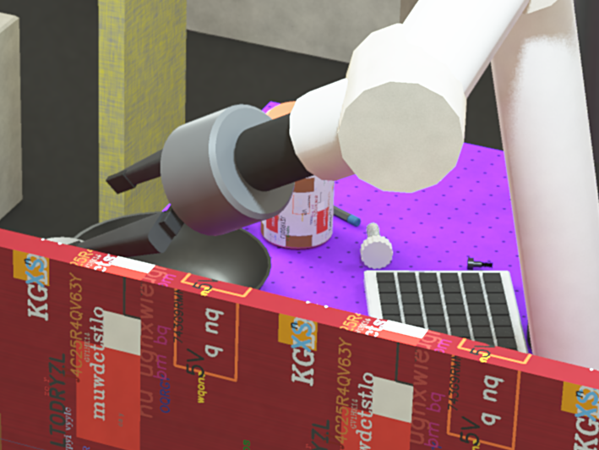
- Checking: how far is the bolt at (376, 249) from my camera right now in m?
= 2.55
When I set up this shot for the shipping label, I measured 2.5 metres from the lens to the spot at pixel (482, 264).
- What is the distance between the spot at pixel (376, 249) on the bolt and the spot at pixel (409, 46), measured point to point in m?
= 0.84
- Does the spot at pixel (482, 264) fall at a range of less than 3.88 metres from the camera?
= yep
